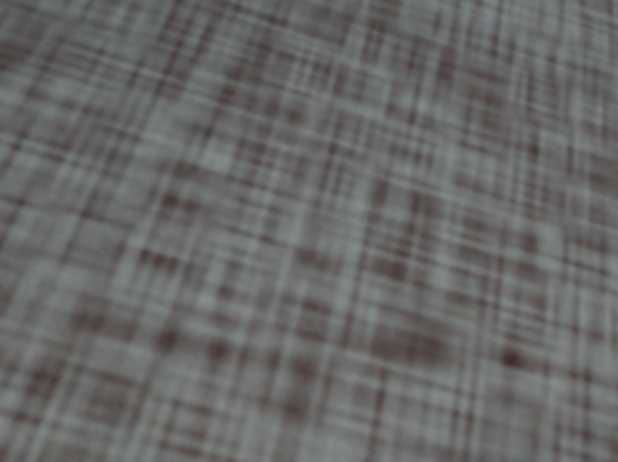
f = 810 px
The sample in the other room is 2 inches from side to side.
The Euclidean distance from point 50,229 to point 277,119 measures 3 inches.
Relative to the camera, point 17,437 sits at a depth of 7.6 inches.
